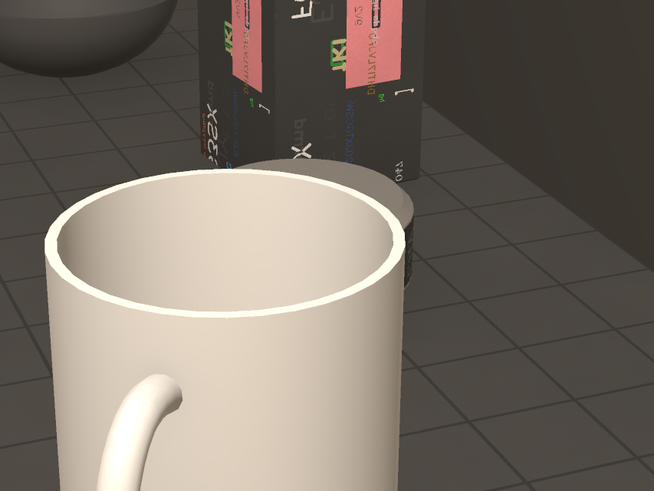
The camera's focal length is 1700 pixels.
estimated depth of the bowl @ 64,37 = 83.1cm
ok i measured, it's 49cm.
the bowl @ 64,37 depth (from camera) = 49cm
